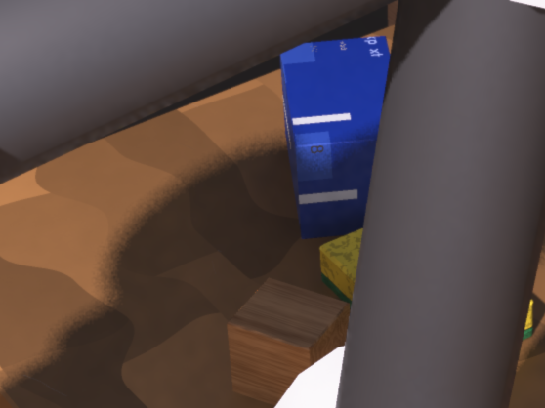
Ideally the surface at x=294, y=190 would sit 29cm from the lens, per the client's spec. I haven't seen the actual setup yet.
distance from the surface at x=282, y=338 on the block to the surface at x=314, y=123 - 17.7cm.
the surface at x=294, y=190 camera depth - 135.7cm.
